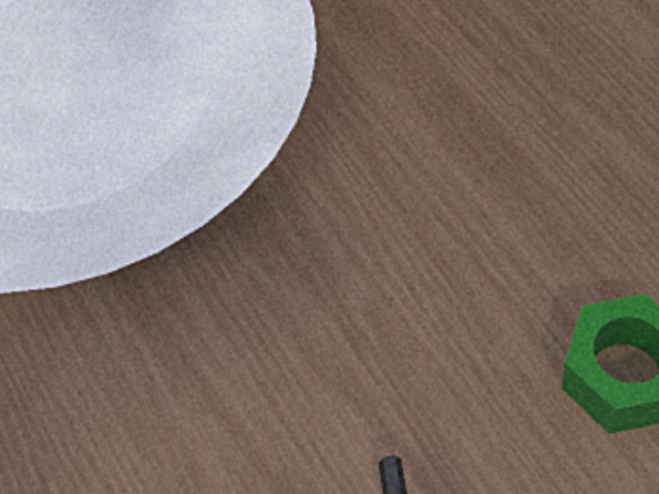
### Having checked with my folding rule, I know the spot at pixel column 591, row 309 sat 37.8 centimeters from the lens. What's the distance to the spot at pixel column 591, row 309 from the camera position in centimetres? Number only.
37.8

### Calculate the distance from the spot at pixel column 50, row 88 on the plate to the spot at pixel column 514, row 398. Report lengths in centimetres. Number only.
23.4

